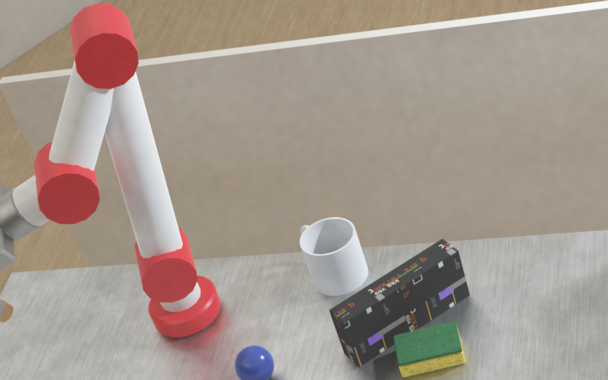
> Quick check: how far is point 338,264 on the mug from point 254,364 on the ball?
0.7 feet
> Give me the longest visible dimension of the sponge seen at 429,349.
0.3 feet
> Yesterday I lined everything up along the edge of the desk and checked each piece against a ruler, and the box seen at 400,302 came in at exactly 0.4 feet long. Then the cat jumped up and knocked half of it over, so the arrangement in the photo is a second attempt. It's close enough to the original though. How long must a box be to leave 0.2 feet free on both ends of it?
0.8 feet
